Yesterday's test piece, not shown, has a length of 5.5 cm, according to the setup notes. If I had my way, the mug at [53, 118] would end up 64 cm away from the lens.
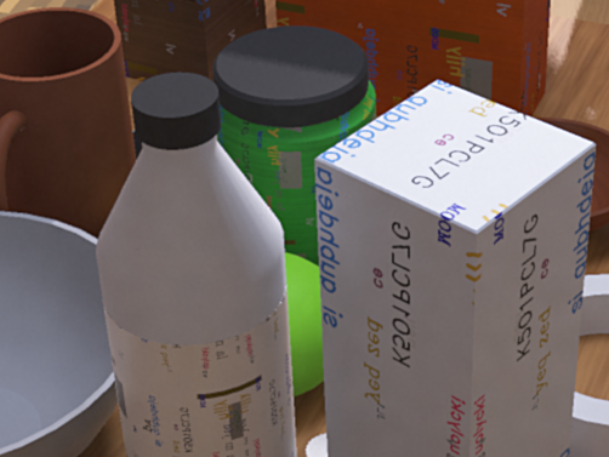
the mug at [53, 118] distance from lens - 74.8 cm
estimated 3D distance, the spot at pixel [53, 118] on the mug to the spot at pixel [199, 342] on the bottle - 22.5 cm
